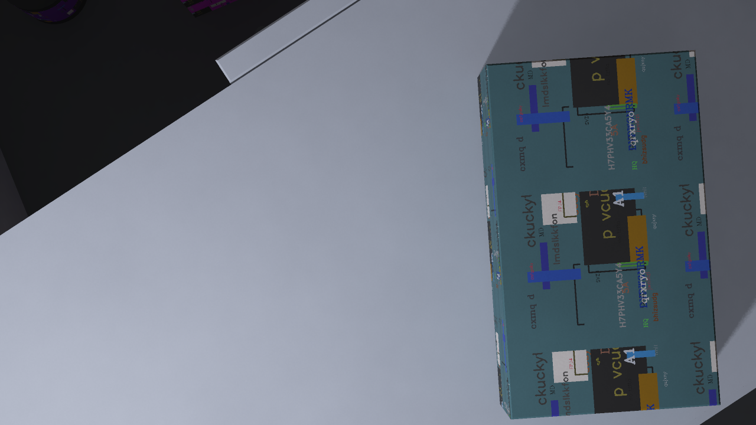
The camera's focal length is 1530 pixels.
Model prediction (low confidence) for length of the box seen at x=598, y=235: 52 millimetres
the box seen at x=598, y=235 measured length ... 165 millimetres
